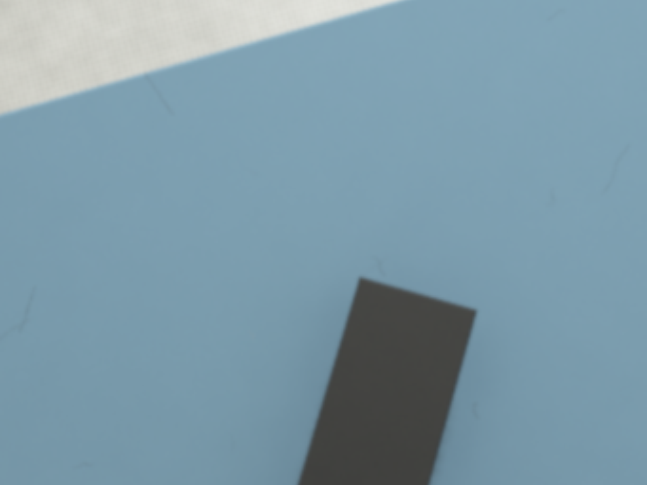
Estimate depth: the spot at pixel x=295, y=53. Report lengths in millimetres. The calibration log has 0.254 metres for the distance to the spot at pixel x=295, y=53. 254 mm.
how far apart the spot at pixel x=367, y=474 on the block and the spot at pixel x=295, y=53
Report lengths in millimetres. 121 mm.
